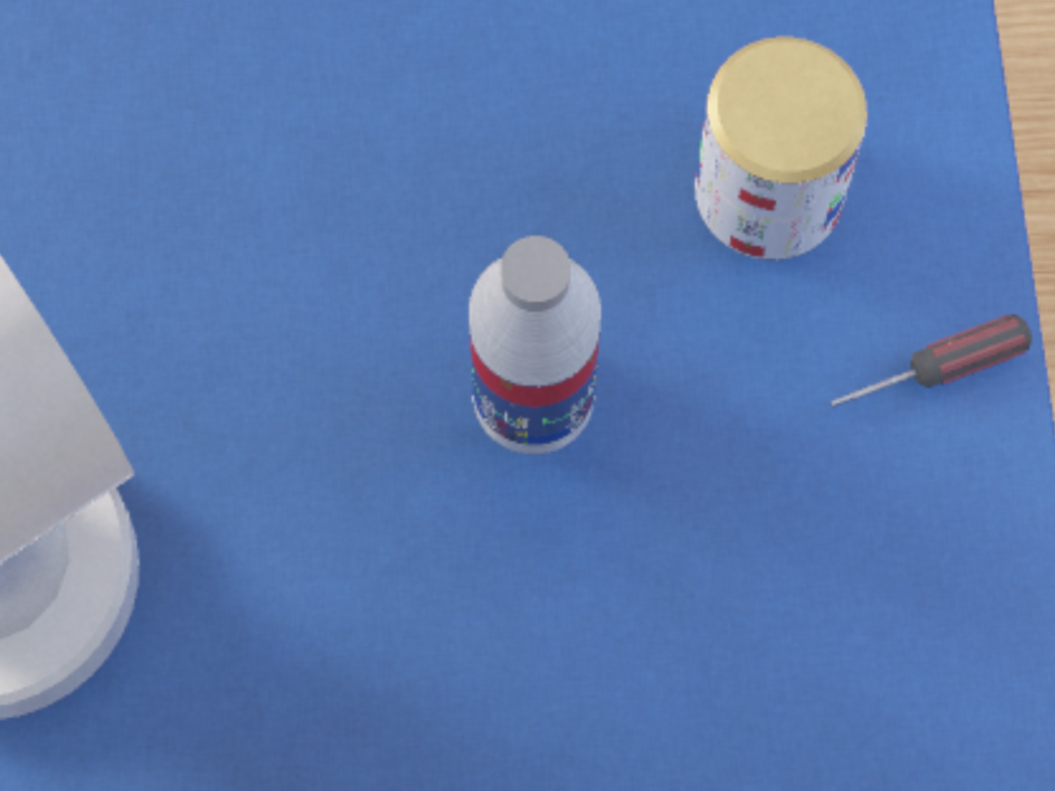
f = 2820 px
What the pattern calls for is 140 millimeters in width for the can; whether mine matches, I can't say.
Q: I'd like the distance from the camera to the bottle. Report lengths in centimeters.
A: About 123 cm
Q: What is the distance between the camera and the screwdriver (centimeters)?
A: About 135 cm
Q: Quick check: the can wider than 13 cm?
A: No
